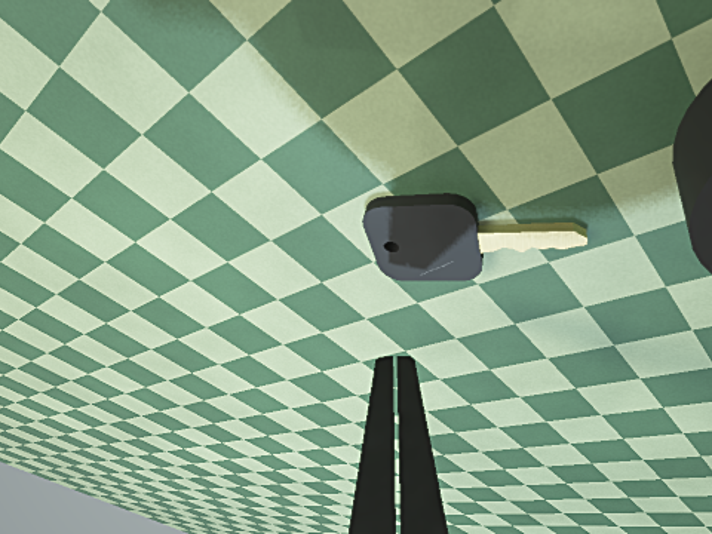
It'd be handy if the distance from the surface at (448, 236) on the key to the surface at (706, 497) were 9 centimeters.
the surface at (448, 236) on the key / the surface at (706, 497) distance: 19 centimeters
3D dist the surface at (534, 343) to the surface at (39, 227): 16 centimeters
